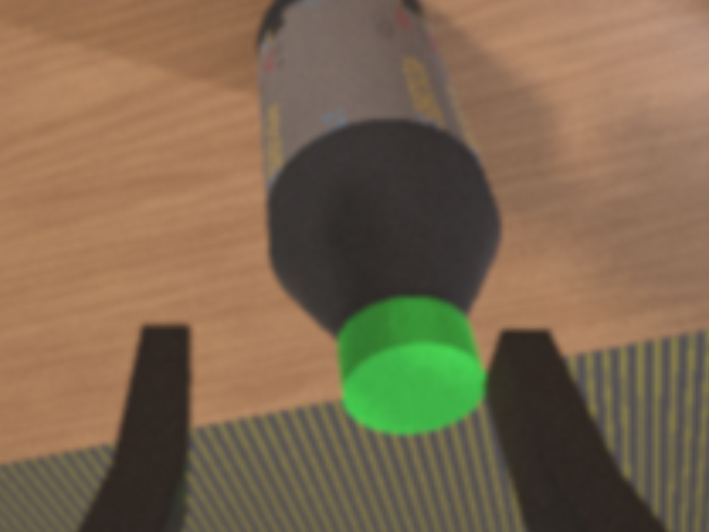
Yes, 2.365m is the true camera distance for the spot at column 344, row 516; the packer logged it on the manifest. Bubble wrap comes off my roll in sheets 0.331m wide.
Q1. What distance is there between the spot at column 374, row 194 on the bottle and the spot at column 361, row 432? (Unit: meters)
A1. 1.936

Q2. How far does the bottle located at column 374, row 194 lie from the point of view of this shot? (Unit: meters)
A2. 0.219

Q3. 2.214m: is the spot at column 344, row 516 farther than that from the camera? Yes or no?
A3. yes

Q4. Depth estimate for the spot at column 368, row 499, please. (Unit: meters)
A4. 2.317

